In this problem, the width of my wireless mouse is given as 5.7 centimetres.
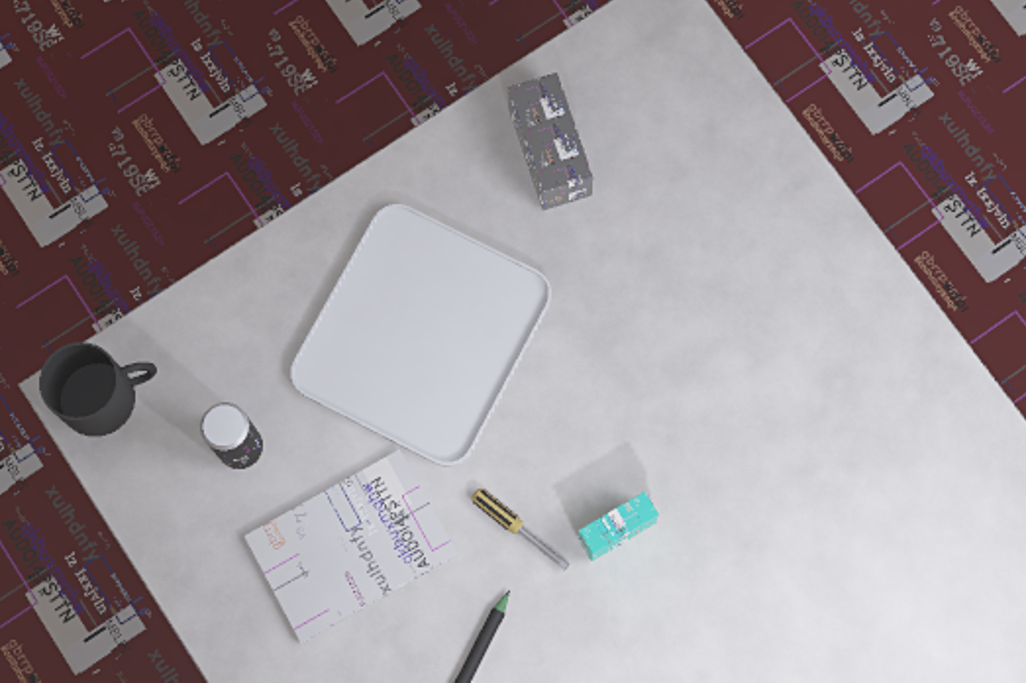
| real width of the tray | 23 centimetres |
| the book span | 20 centimetres |
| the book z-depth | 243 centimetres |
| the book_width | 14 centimetres |
